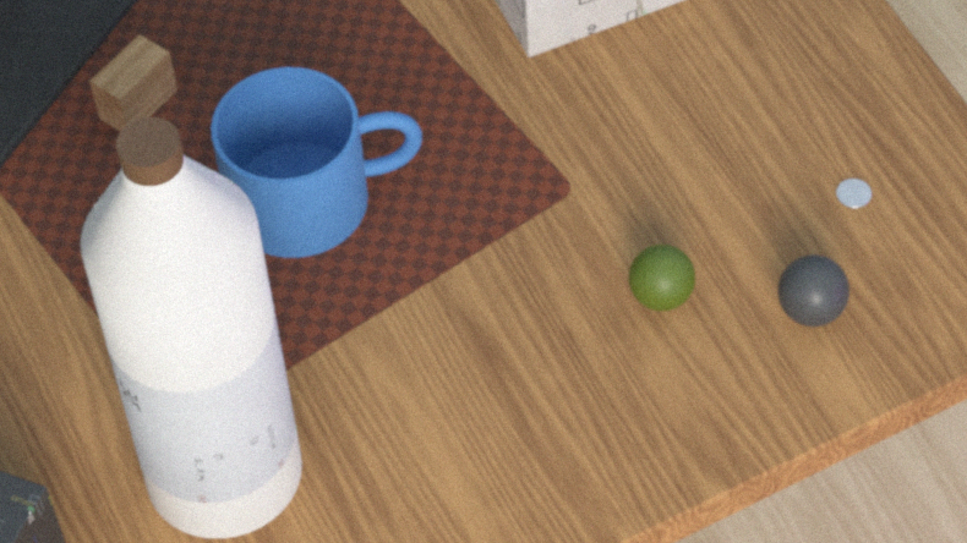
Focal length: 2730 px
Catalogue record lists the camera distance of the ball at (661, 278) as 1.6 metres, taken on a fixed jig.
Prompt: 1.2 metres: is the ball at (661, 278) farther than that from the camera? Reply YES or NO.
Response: YES

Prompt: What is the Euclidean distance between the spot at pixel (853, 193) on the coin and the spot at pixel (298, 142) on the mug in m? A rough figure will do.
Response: around 0.3 metres

